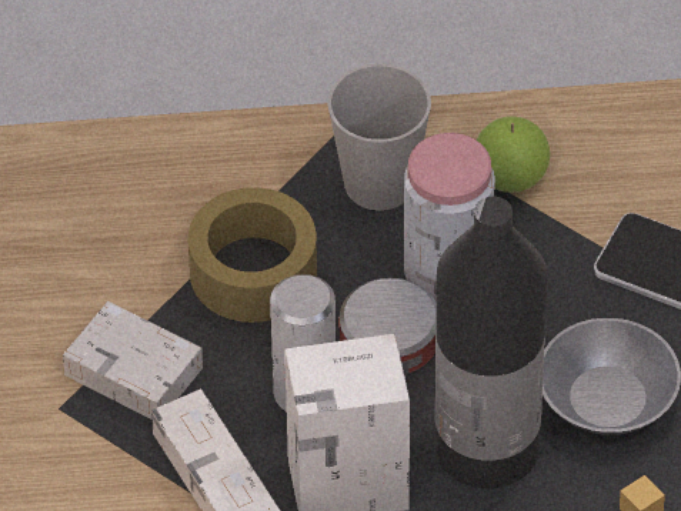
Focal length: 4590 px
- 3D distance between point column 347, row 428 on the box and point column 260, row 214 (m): 0.32
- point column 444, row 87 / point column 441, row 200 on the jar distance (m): 1.1
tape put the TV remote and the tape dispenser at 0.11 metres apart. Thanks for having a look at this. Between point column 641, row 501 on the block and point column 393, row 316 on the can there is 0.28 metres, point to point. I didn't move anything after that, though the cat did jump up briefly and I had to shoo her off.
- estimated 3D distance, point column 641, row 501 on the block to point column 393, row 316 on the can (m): 0.28
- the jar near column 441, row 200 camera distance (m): 3.87
